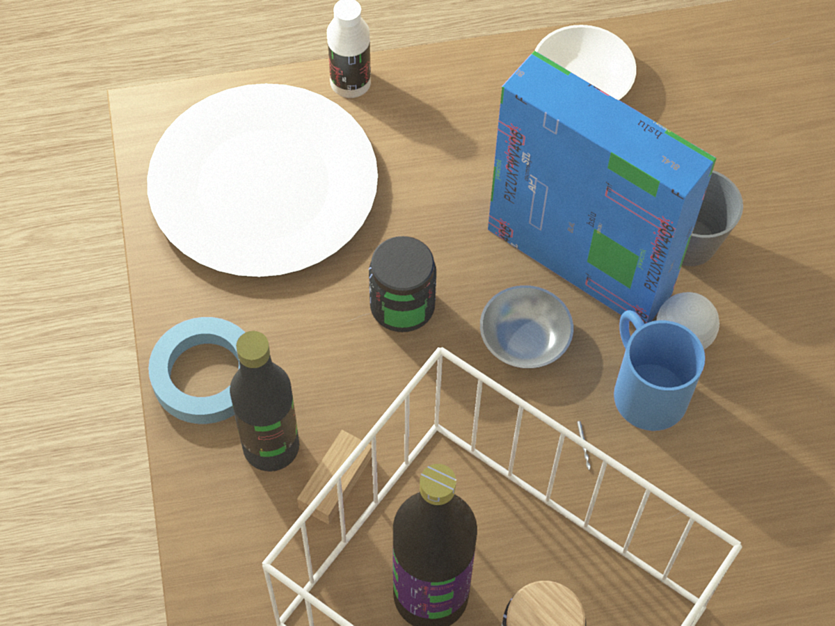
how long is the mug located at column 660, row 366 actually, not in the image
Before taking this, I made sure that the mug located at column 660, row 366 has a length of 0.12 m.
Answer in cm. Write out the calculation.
Real span: about 12.0 cm (as stated)
No estimate is needed, so the answer is 12.0 cm.
